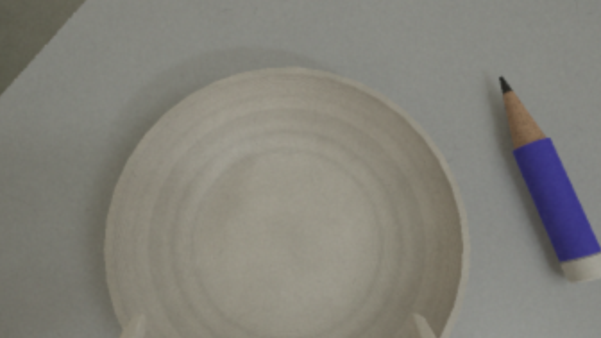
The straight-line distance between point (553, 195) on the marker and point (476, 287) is 57 millimetres.
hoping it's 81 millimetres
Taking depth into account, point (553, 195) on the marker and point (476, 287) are 57 millimetres apart.
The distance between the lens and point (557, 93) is 267 millimetres.
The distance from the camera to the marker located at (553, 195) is 233 millimetres.
